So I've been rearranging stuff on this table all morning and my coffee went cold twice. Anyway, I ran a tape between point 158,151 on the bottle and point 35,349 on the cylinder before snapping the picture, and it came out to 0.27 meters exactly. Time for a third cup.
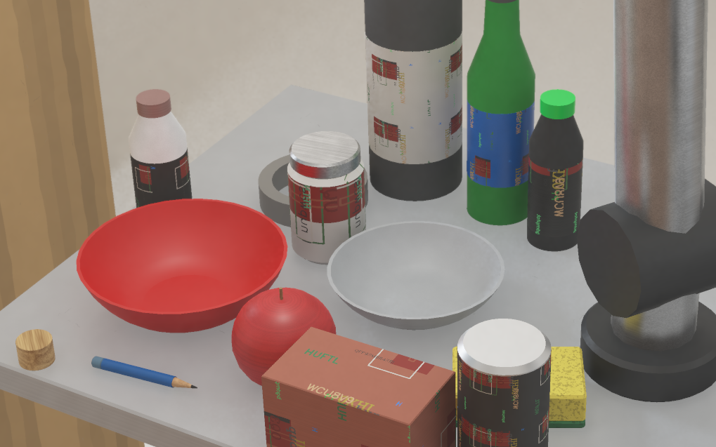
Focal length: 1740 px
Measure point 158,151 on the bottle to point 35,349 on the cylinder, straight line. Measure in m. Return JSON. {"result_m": 0.27}
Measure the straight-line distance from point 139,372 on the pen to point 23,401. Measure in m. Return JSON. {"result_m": 0.79}
